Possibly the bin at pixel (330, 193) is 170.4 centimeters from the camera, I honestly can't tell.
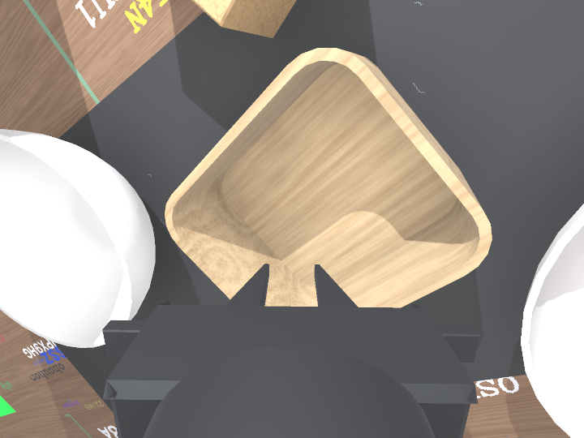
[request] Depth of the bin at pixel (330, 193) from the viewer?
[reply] Maybe 19.7 centimeters.
